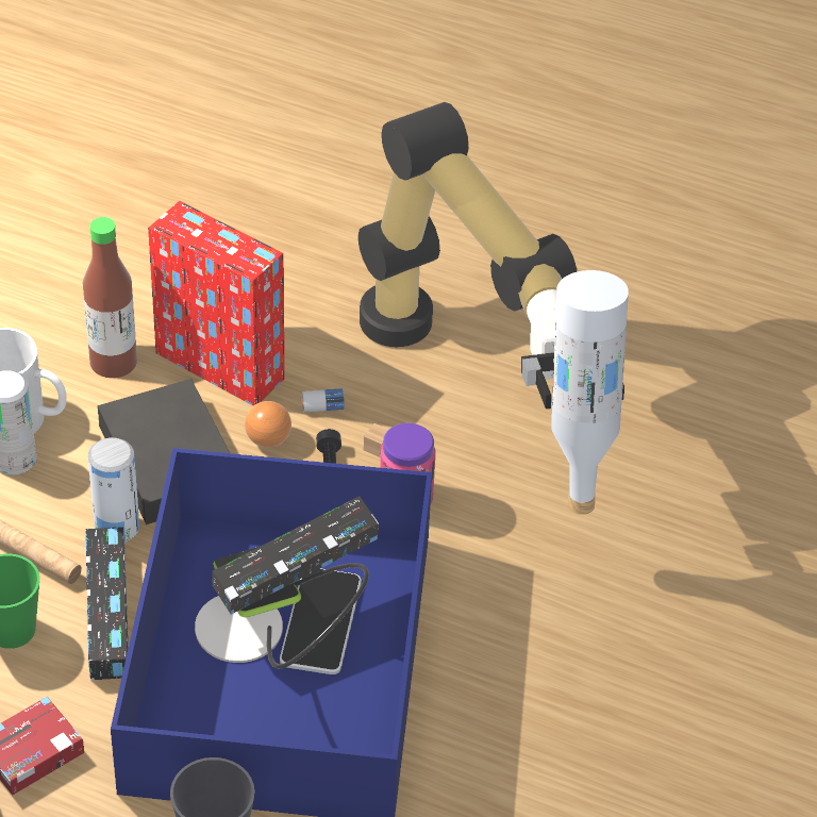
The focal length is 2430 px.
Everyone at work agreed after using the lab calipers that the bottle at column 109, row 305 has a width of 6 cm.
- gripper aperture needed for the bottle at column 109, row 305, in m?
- 0.06 m
